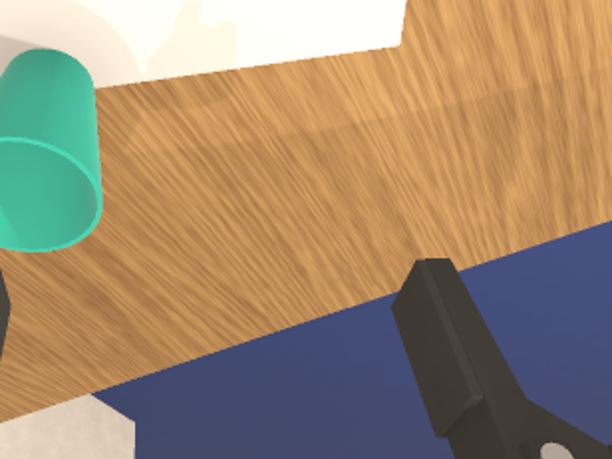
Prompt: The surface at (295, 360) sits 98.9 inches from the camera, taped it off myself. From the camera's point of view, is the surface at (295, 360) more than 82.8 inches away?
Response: Yes.

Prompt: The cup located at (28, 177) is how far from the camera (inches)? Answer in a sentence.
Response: The camera is 17.4 inches from the cup located at (28, 177).

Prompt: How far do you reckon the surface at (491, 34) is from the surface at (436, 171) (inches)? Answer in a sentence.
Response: It comes to 5.9 inches.

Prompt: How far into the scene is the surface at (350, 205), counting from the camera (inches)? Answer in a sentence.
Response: That's 25.3 inches.

